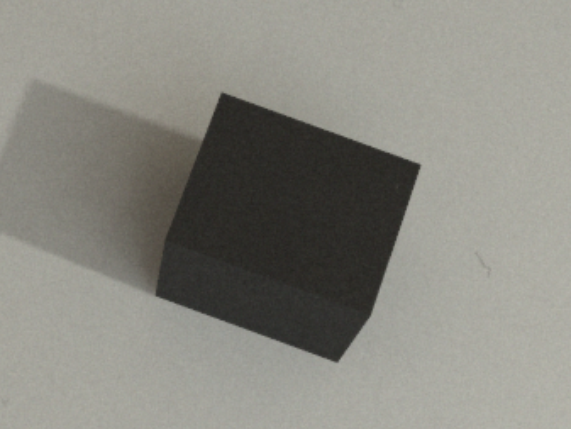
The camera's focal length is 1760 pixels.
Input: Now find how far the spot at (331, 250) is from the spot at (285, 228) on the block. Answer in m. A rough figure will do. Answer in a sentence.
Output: The segment joining the spot at (285, 228) on the block and the spot at (331, 250) has a length of 0.01 meters.
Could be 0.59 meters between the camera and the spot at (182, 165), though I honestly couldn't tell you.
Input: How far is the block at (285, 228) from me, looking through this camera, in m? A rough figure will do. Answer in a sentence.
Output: The camera sees the block at (285, 228) at a depth of 0.36 meters.
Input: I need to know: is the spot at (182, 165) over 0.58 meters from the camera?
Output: No.
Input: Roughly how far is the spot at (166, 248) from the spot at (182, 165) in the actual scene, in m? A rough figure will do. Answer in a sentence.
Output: The straight-line distance between the spot at (166, 248) and the spot at (182, 165) is 0.05 meters.
